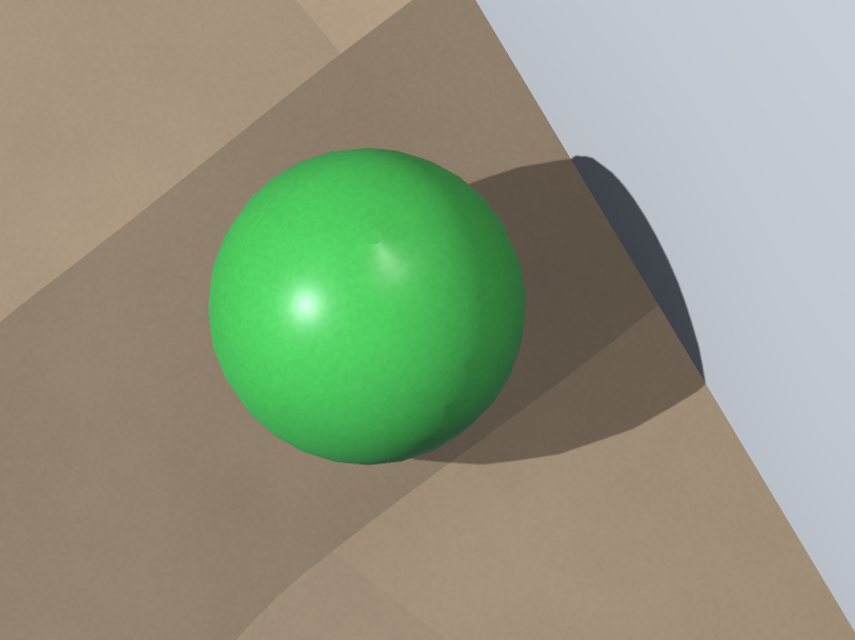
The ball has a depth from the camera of 574 millimeters.
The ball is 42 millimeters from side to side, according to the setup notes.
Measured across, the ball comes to 42 millimeters.
